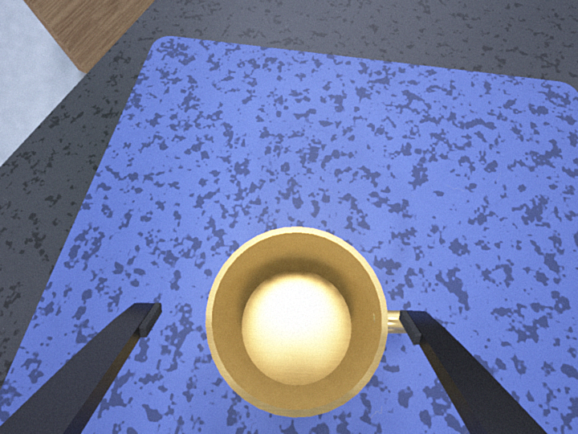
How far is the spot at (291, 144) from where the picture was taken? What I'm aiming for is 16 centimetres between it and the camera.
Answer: 31.4 centimetres
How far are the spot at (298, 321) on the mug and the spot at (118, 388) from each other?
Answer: 14 centimetres
